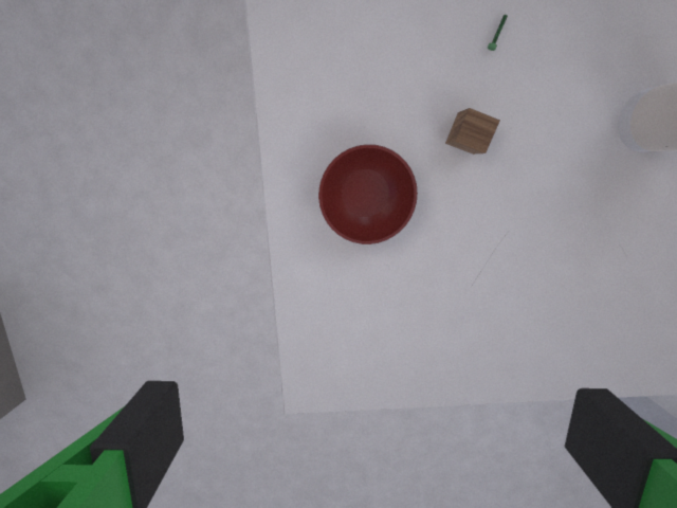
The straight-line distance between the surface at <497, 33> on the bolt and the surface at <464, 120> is 8.5 cm.
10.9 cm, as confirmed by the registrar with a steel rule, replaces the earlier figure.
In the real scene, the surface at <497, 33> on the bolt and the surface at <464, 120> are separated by 10.9 cm, point to point.
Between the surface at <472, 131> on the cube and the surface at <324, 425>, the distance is 190.8 cm.
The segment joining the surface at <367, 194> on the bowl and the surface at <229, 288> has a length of 144.5 cm.
